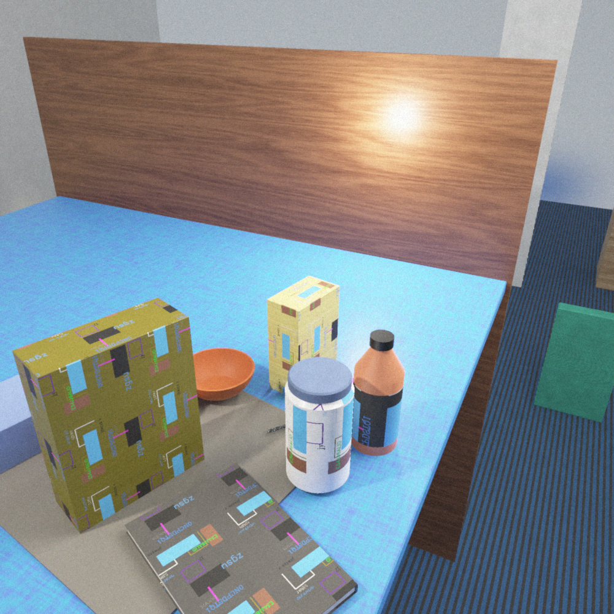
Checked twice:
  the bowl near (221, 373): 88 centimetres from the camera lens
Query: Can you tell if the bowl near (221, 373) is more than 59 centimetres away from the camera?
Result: Yes
